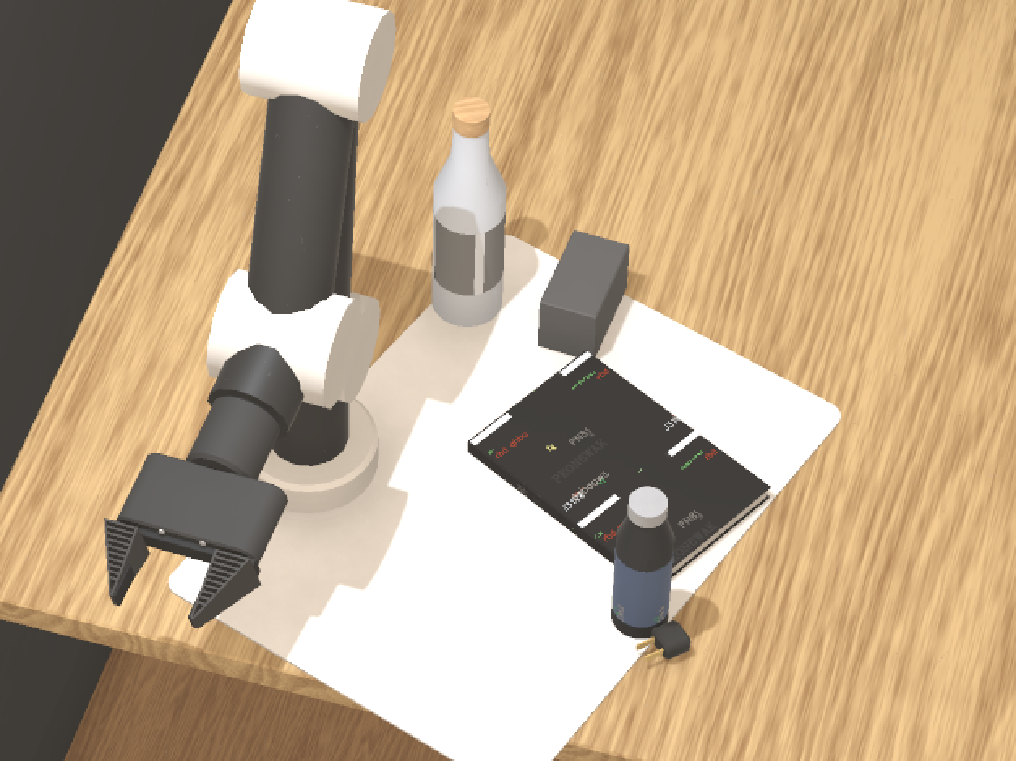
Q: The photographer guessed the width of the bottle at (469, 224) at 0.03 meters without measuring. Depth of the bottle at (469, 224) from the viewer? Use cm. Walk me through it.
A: Real size ~ 5.8 cm
Endpoints: (433, 211), (504, 212)
Size in pixels = sqrt((504 - 433)**2 + (212 - 211)**2) = 71 px
Focal length ~ 4080 px
Depth = focal length * real size / size in pixels = 4080 * 5.8 / 71 = 333.3 cm
